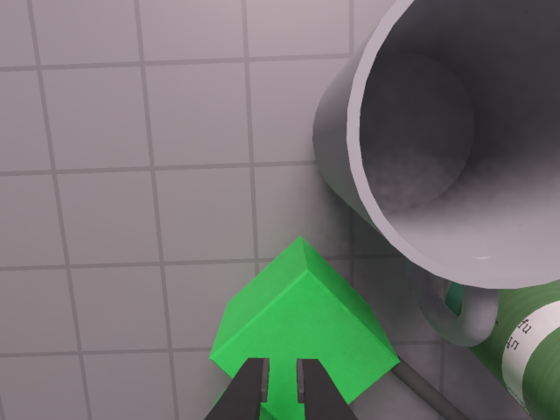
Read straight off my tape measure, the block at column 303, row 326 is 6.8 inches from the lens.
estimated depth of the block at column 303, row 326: 6.8 inches
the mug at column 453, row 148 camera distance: 8.5 inches
